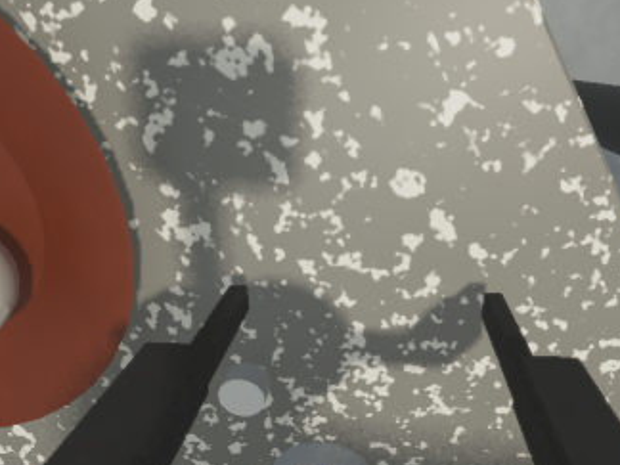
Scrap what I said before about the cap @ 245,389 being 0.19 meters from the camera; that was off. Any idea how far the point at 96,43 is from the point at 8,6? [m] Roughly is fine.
0.03

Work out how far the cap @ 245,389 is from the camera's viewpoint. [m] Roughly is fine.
0.22

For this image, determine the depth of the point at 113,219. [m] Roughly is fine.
0.19

